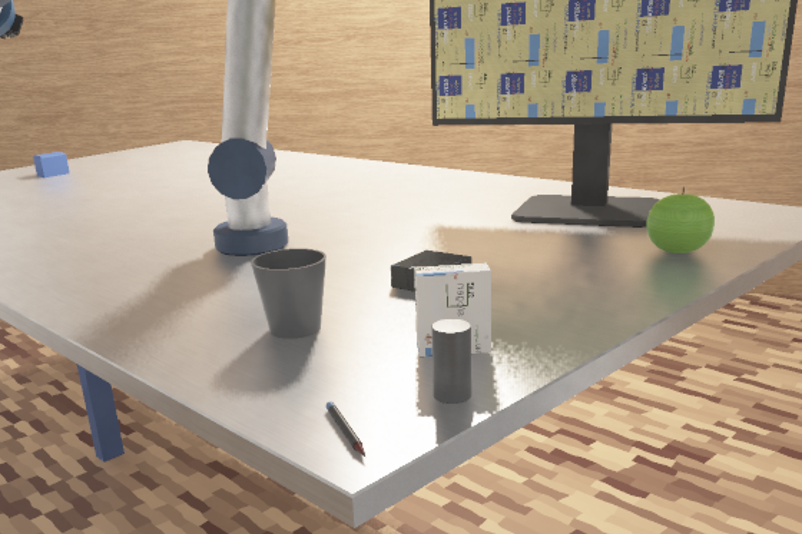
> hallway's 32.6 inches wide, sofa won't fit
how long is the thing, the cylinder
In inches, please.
2.9 inches
